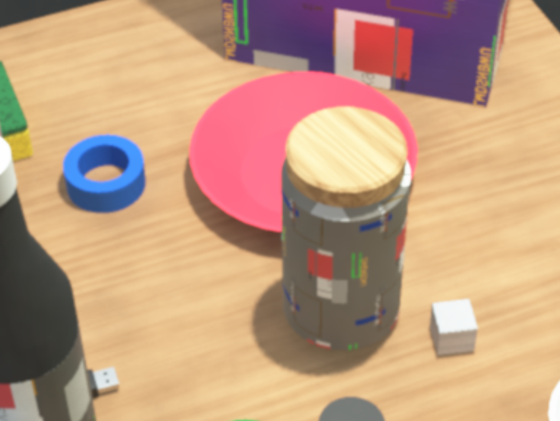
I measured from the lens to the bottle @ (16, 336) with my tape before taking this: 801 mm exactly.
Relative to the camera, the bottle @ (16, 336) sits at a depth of 801 mm.
